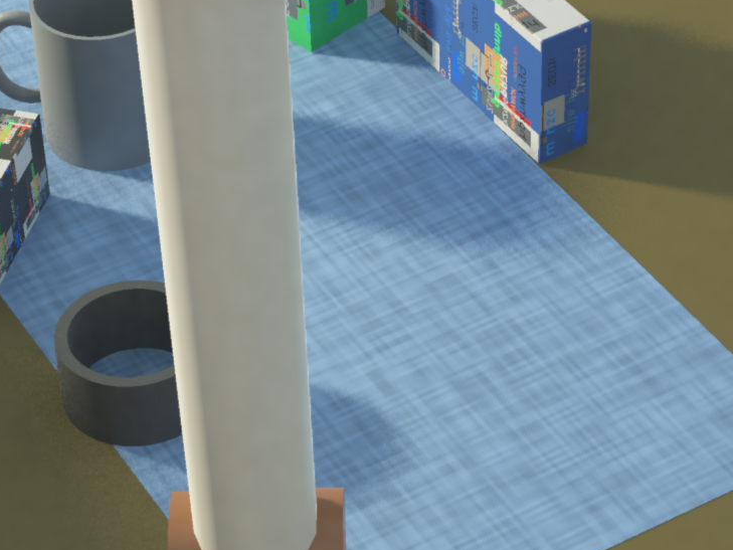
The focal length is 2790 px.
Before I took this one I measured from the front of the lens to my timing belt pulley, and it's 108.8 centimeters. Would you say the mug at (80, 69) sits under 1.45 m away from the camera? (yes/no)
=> no
